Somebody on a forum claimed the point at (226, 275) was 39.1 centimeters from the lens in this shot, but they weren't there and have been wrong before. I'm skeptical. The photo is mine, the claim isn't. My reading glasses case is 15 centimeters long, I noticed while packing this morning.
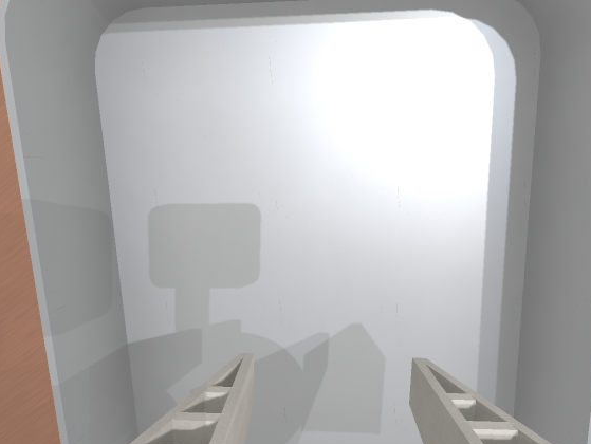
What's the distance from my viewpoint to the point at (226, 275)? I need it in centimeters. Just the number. 19.5
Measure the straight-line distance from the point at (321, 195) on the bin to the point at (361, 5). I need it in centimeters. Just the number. 8.2
